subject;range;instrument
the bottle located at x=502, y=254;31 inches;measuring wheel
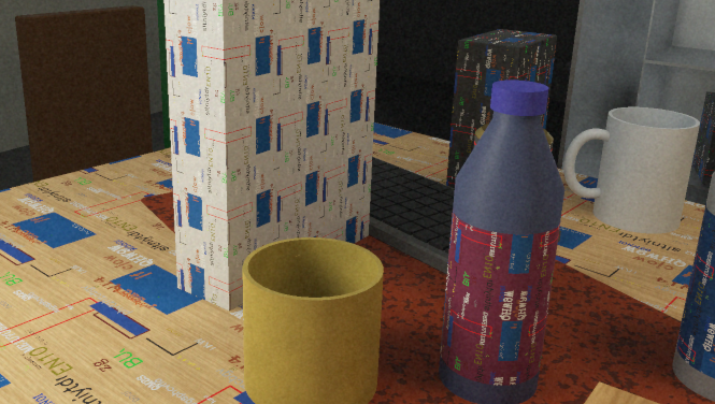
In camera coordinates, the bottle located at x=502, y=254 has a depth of 31 inches.
